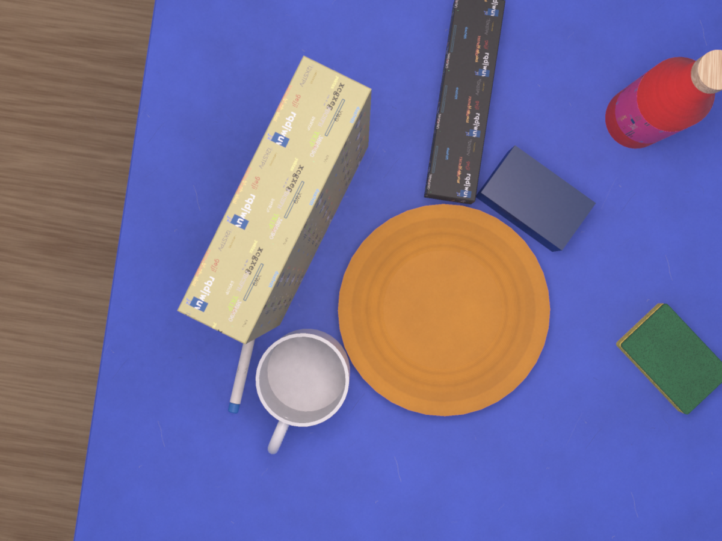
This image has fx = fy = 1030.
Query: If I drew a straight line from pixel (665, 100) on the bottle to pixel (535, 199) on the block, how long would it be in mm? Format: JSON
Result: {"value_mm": 159}
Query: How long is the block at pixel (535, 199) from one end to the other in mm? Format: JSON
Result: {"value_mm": 94}
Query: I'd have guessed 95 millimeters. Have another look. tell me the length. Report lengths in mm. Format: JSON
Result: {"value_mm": 94}
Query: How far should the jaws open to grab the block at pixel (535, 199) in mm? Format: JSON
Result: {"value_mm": 61}
